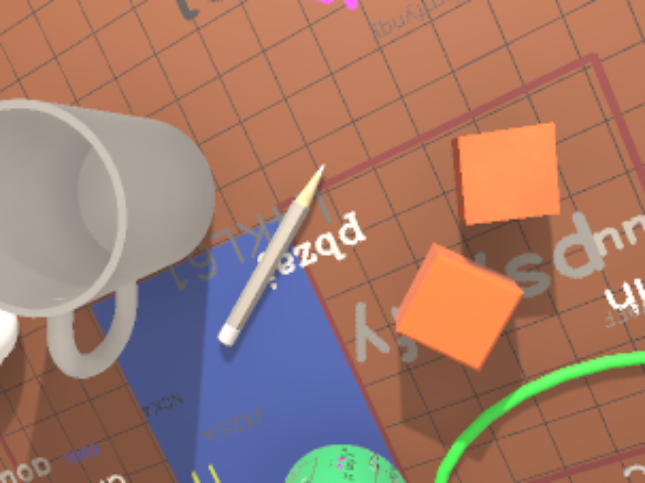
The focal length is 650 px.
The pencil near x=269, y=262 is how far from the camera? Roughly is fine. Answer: 12 in
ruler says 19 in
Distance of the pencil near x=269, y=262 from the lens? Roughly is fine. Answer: 19 in
